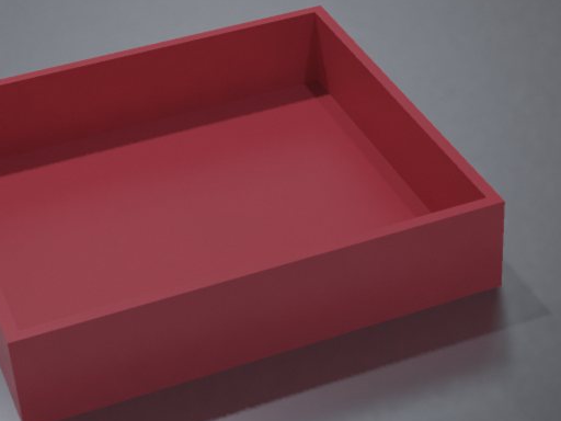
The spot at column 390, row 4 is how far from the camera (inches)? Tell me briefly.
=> It's 25.6in away.
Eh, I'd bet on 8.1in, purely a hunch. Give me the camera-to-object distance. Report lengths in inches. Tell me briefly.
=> It's 25.6in away.
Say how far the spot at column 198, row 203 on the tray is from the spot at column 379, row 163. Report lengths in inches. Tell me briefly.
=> Around 2.7in.
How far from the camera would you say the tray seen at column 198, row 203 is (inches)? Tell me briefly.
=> About 20.9in from the camera.
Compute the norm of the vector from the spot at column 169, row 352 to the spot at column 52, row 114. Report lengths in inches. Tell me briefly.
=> I'd say 5.6in.
